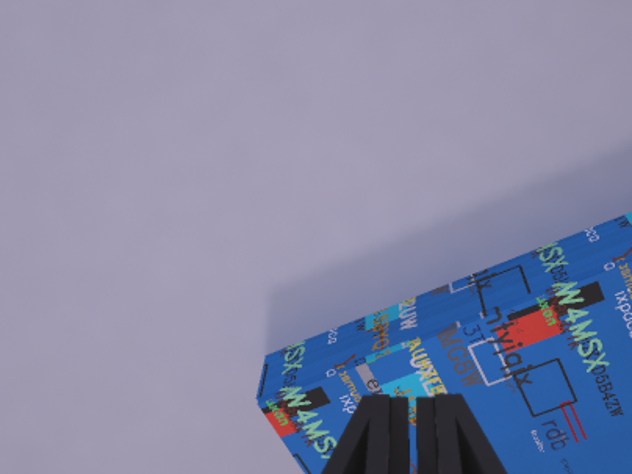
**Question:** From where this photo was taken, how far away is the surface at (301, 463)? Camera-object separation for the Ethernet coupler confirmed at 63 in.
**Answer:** 7 in

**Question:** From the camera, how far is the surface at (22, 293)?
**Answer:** 8 in

